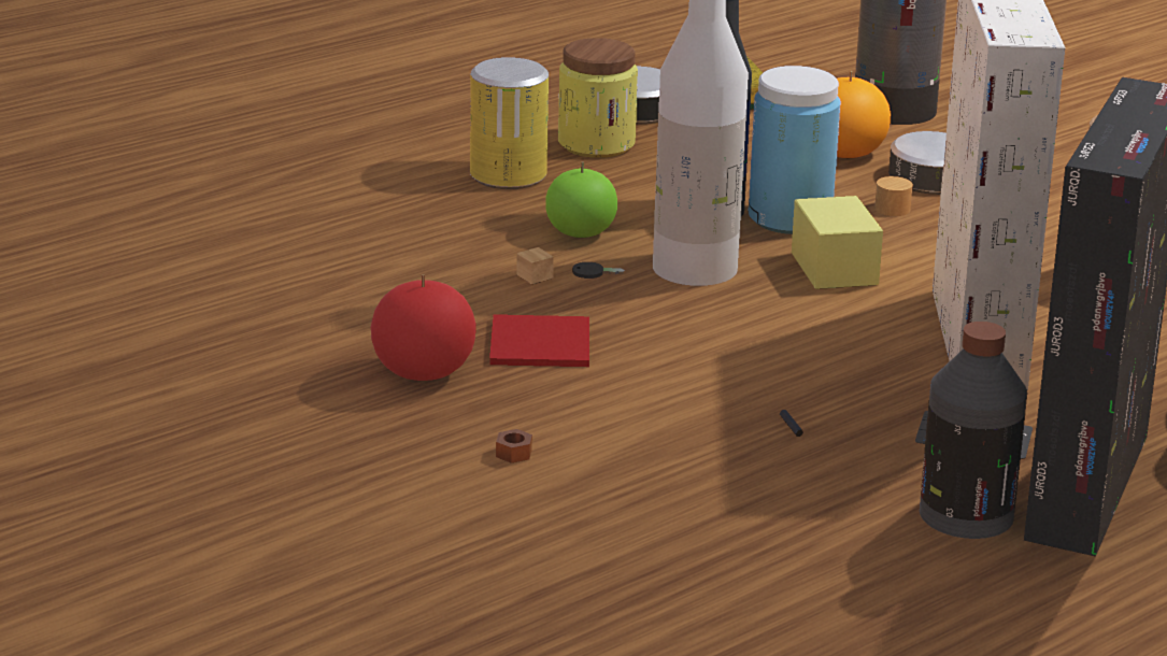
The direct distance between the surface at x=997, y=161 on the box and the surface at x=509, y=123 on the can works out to 1.9 feet.
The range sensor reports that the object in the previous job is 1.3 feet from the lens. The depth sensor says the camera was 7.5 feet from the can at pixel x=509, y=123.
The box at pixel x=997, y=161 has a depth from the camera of 6.2 feet.
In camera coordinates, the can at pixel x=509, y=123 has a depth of 7.5 feet.
